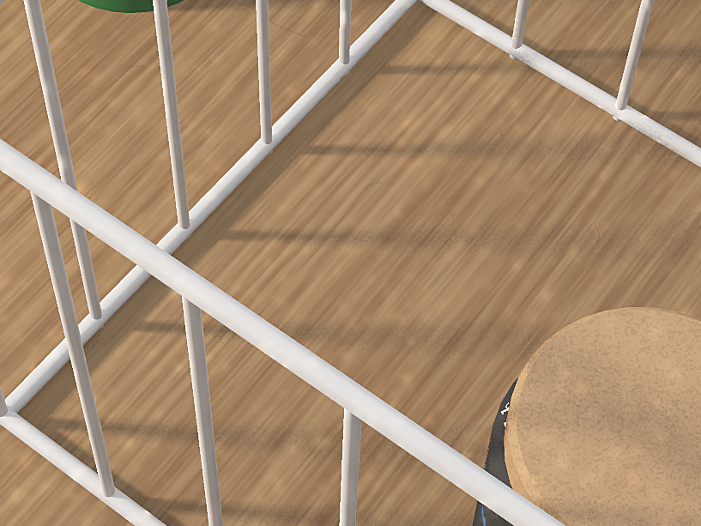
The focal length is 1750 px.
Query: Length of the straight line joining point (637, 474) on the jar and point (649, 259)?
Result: approx 21.2cm
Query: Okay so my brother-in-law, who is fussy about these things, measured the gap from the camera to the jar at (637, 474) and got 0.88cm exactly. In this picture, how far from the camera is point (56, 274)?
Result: Around 45.6cm.
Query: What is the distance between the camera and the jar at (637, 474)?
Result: About 43.8cm, going by the photo. Is 0.88cm a typo?
